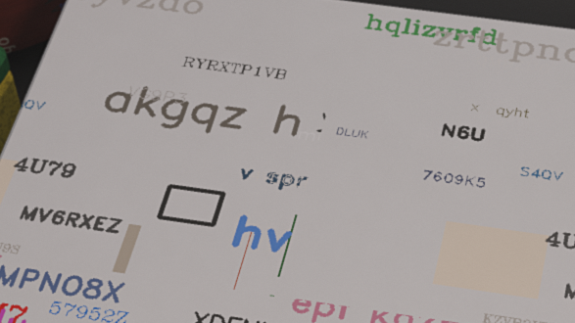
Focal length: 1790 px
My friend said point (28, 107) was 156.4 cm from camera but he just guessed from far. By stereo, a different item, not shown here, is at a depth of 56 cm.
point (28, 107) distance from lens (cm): 34.3
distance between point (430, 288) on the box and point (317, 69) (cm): 5.6
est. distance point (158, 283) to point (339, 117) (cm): 4.9
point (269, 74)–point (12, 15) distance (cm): 10
